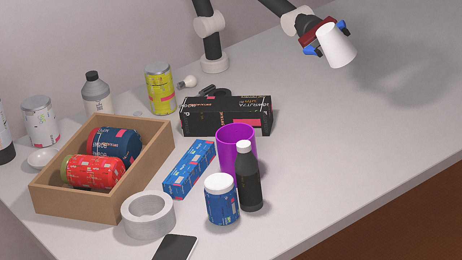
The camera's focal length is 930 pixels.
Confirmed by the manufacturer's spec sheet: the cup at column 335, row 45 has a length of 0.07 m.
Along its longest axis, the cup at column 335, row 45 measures 0.07 m.
